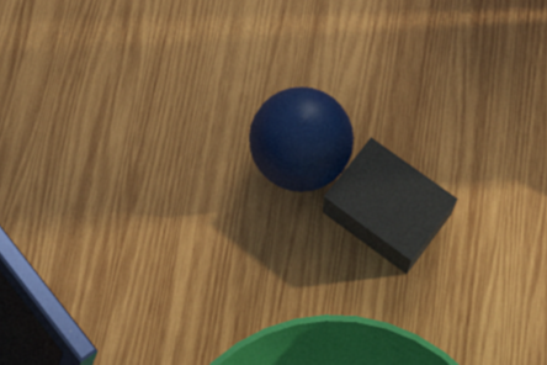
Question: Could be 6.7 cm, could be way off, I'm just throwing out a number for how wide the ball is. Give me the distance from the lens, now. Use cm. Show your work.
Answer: Real size ≈ 5.5 cm
Opposite edges: (264, 102), (337, 175)
Size in pixels = √((337 - 264)² + (175 - 102)²) = 103 px
Focal length ≈ 1230 px
Distance = focal length × real size / size in pixels = 1230 × 5.5 / 103 = 65.7 cm
